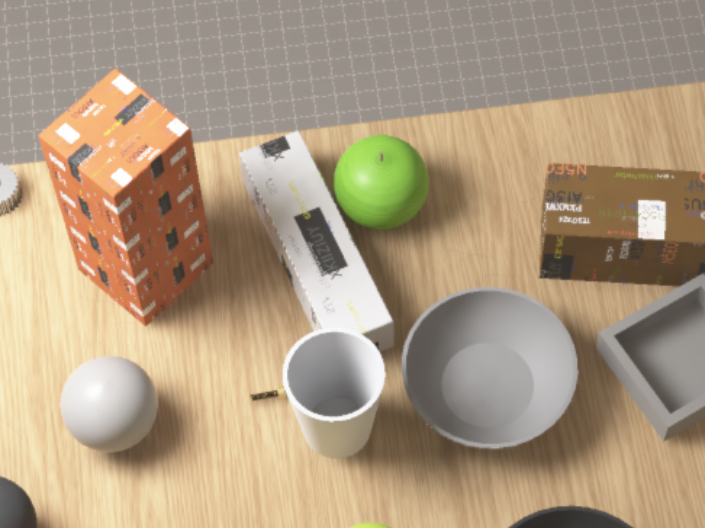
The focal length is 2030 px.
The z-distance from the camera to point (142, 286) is 1.43 m.
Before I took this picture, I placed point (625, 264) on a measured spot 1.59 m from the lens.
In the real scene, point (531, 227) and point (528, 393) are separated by 0.15 m, point to point.
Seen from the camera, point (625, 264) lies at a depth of 1.59 m.
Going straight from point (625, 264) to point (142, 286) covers 0.38 m.
